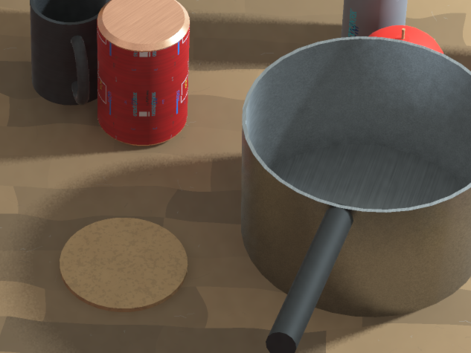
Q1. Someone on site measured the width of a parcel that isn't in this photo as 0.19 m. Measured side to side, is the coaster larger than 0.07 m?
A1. yes

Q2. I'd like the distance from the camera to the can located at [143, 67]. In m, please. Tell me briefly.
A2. Looks like 2.13 m.

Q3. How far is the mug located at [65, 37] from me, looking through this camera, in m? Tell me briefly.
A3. Somewhere near 2.17 m.

